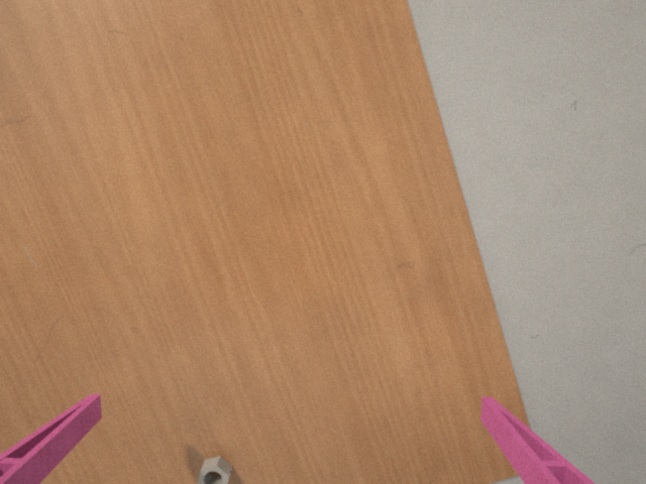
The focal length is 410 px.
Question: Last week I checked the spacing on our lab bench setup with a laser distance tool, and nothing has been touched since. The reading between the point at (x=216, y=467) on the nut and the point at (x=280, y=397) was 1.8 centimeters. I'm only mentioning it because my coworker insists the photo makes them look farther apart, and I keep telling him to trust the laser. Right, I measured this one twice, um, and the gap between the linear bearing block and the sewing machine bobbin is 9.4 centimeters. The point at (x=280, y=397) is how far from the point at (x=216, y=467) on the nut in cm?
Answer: 1.8 centimeters

